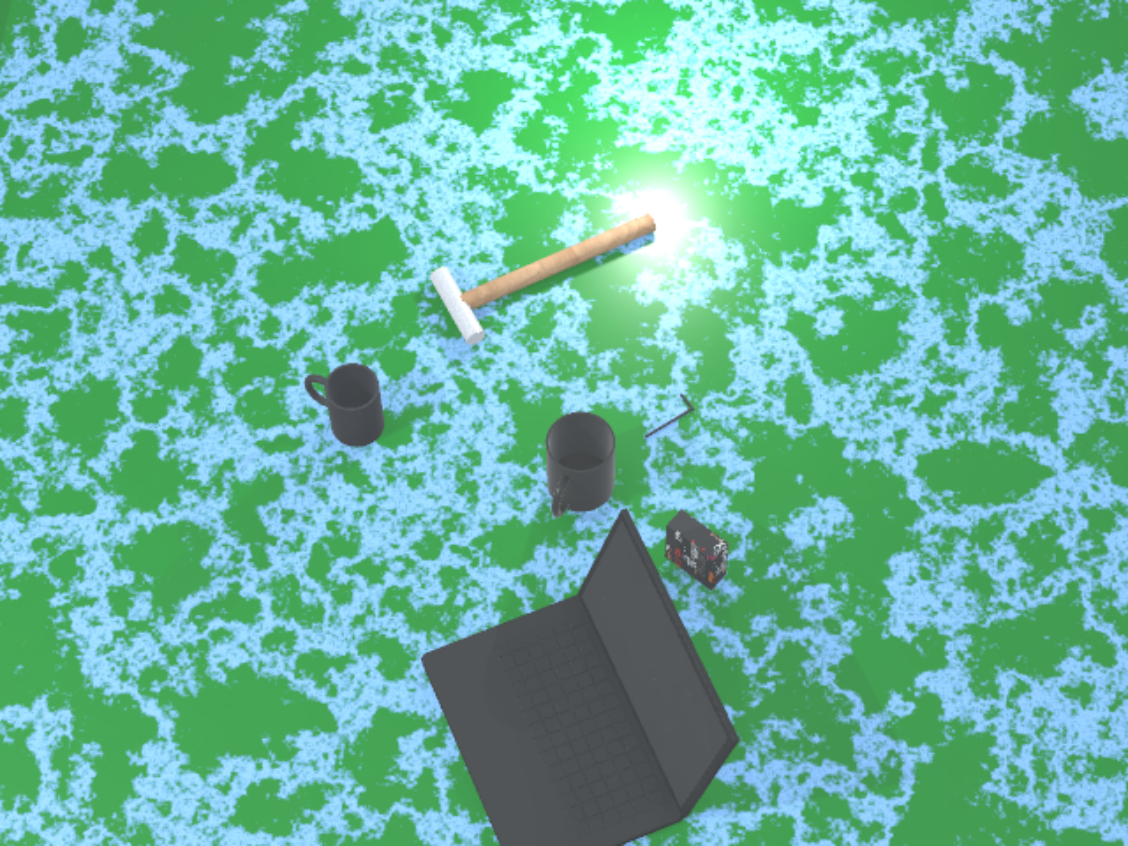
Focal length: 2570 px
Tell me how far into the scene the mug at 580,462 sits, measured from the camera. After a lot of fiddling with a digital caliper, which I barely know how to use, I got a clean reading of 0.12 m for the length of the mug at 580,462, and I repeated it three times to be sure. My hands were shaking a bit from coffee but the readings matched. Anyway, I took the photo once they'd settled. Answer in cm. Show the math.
Actual span = 12.0 cm (as stated)
Opposite edges: (580, 413), (580, 512)
Span in pixels = 512 − 413 = 99 px
Distance from the camera = focal length × actual span ÷ span in pixels = 2570 × 12.0 ÷ 99 = 311.5 cm
